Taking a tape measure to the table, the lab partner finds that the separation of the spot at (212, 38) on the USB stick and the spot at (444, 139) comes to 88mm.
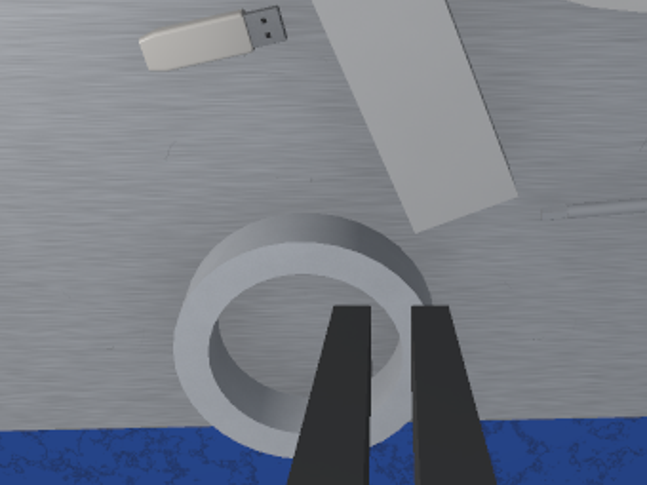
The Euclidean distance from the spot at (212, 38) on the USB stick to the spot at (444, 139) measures 88mm.
